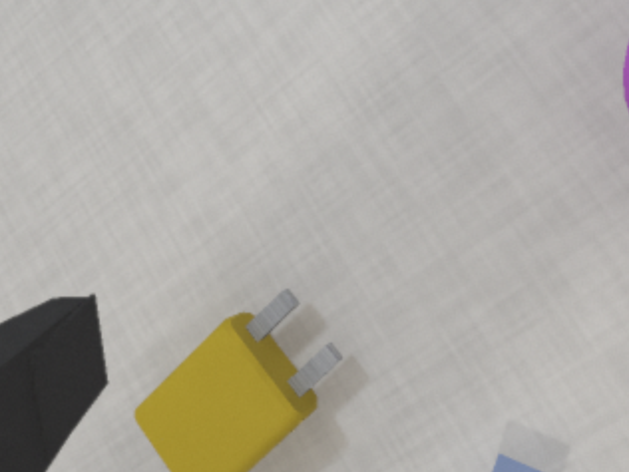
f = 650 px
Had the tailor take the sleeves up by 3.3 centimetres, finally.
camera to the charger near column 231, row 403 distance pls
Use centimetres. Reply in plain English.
21.7 centimetres or so.

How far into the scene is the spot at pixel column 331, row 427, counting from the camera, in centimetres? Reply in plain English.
Roughly 22.4 centimetres from the viewpoint.

